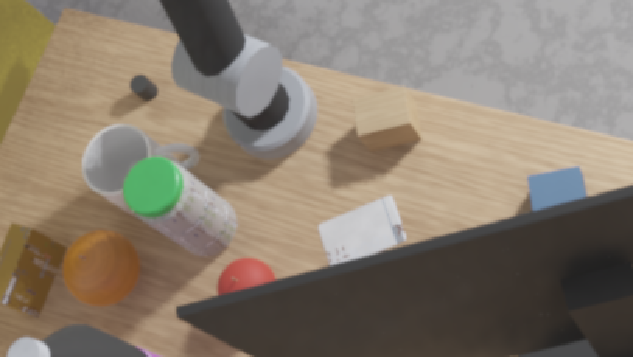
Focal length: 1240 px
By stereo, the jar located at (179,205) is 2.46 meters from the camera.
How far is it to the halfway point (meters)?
1.23

